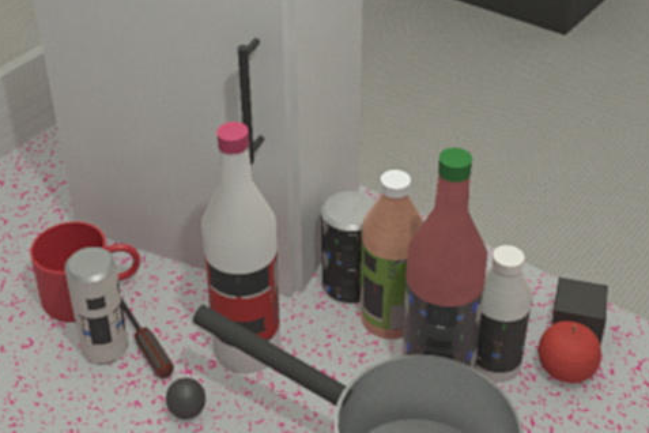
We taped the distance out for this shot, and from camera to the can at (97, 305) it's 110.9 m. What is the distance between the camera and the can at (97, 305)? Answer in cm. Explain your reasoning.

110.9 m can't be right, so I'll go by the picture.
True size ≈ 5.2 cm
Edge pixels: (73, 310), (121, 302)
Apparent size = sqrt((121 - 73)^2 + (310 - 302)^2) = 49 px
Focal length ≈ 1040 px
Distance = focal length * true size / apparent size = 1040 * 5.2 / 49 = 110.4 cm
